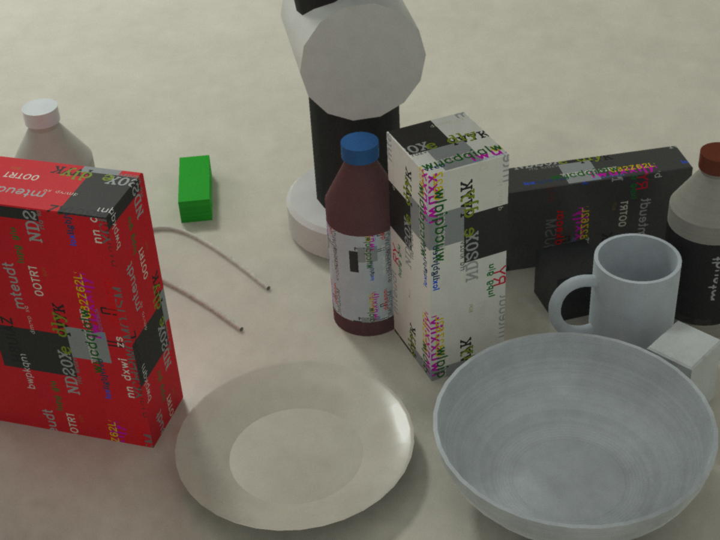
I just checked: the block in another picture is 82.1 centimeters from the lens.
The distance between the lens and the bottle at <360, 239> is 97.1 centimeters.
